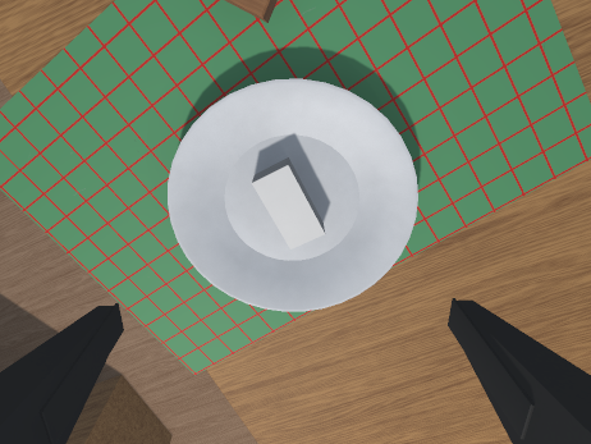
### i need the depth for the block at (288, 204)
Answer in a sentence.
The depth is 307 millimetres.

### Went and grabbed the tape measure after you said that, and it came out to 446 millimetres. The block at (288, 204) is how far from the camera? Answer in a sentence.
The camera is 446 millimetres from the block at (288, 204).

